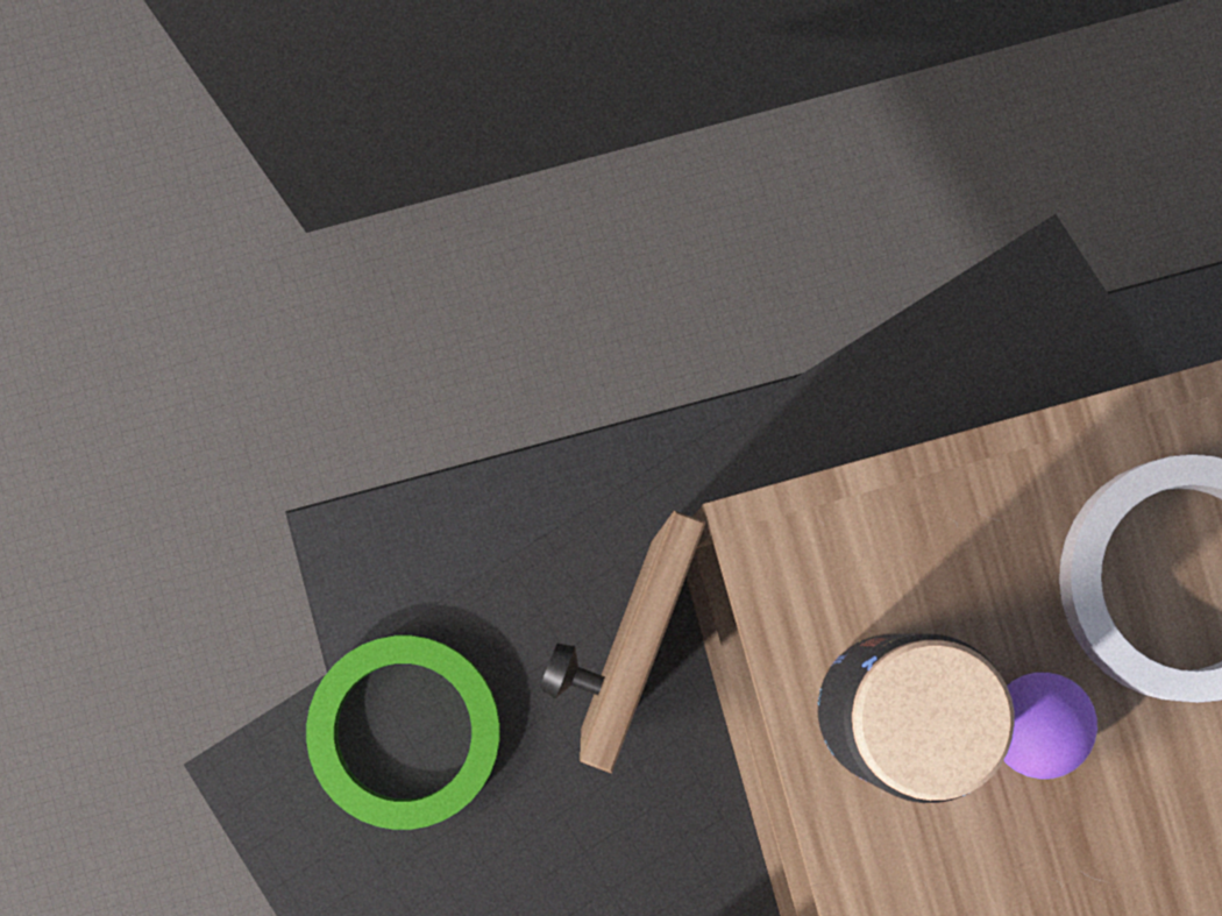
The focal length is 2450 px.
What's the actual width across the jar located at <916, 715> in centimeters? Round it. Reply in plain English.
I'd estimate 6 centimetres.
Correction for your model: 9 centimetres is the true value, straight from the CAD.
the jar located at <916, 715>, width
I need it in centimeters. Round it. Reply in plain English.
9 centimetres wide.
